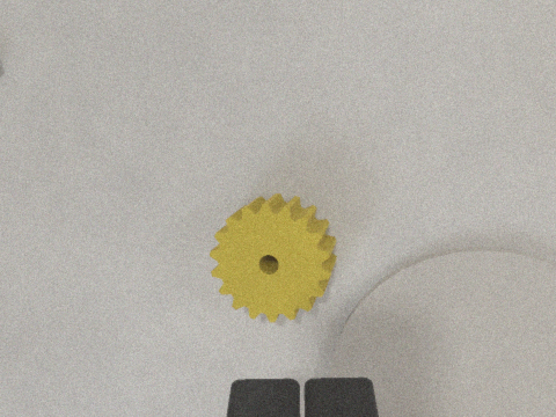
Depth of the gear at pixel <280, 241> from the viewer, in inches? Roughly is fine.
about 6 in

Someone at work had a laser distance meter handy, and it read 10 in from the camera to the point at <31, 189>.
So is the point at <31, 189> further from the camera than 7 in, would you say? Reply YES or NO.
YES

